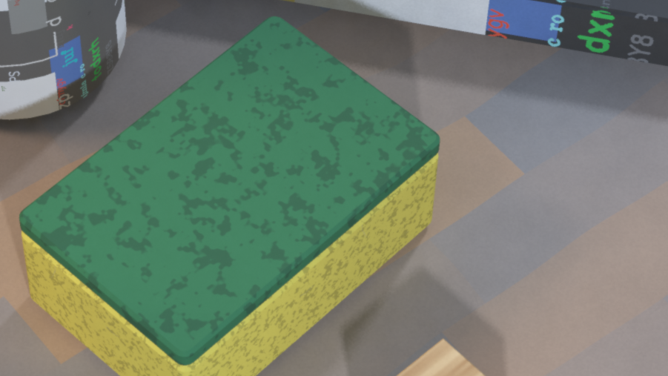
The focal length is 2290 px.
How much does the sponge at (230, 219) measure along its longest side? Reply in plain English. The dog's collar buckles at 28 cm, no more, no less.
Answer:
Along its longest axis, the sponge at (230, 219) measures 10.2 cm.
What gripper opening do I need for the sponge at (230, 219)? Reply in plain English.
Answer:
Edge to edge, the sponge at (230, 219) spans 7.1 cm.
